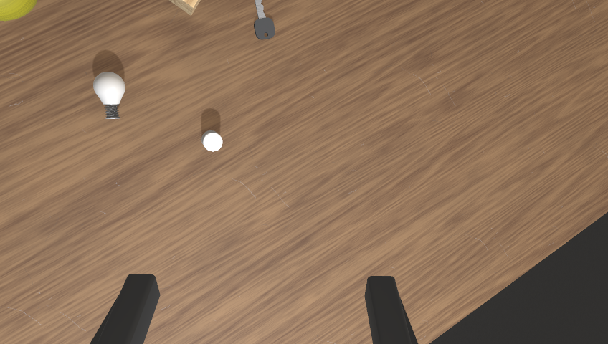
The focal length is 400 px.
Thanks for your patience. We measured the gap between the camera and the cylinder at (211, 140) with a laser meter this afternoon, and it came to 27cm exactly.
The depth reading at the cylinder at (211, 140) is 27cm.
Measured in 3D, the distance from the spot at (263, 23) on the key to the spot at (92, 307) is 23.5cm.
